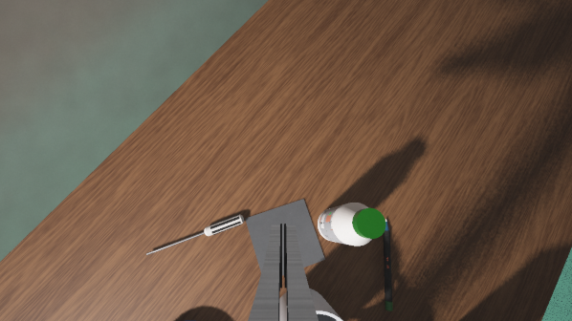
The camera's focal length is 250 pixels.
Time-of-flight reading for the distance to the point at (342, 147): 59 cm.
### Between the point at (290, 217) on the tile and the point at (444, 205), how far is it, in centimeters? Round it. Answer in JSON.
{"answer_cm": 35}

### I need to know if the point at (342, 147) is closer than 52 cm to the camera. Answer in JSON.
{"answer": false}

